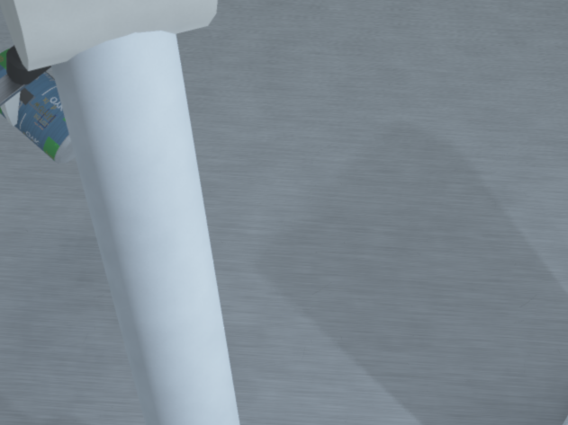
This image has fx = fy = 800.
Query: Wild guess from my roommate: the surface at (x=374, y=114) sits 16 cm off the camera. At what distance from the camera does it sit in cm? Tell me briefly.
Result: About 111.4 cm from the camera.
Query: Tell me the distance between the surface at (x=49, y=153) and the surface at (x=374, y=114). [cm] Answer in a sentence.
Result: I get 47.4 cm.
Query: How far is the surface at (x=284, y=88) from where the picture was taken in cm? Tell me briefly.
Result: Maybe 114.5 cm.
